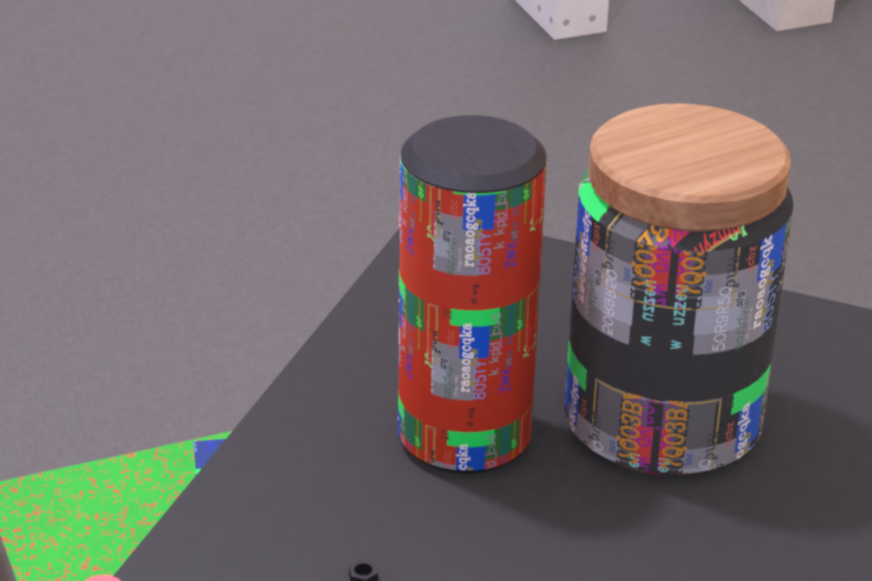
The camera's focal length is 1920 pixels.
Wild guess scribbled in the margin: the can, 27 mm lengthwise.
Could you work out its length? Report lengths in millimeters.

Estimated 139 mm.

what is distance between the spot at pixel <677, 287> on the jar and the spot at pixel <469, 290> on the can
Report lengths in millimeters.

Around 75 mm.

